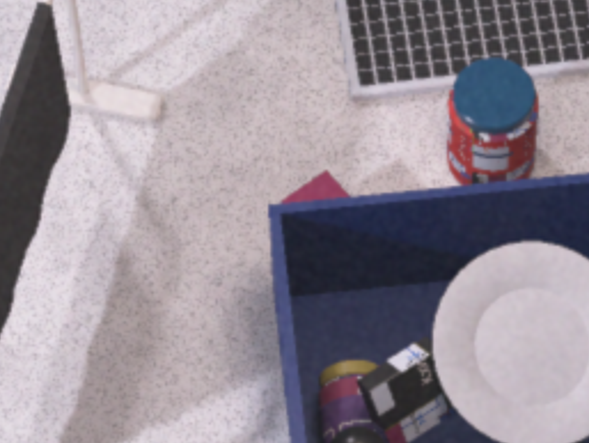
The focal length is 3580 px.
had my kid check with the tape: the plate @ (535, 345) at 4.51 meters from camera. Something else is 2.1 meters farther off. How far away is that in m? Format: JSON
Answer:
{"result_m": 6.61}
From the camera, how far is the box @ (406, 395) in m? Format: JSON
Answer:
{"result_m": 4.48}
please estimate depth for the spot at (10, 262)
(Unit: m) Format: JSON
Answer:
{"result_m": 4.58}
